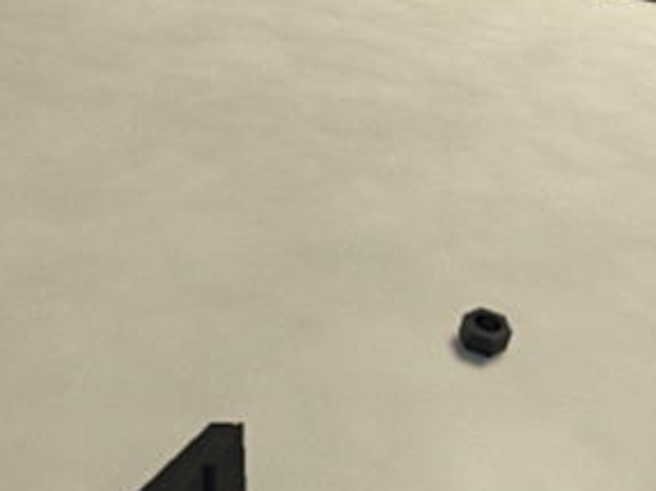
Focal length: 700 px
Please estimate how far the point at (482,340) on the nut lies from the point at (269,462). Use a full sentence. A straight line from the point at (482,340) on the nut to the point at (269,462) would be 3 in long.
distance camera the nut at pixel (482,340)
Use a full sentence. The distance from the camera to the nut at pixel (482,340) is 9 in.
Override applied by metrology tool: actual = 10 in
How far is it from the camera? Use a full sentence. Relative to the camera, the nut at pixel (482,340) sits at a depth of 10 in.
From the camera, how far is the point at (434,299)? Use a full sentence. The camera sees the point at (434,299) at a depth of 11 in.
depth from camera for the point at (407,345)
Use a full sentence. Measured from the camera, the point at (407,345) is 10 in away.
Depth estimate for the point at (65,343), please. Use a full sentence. Relative to the camera, the point at (65,343) sits at a depth of 9 in.
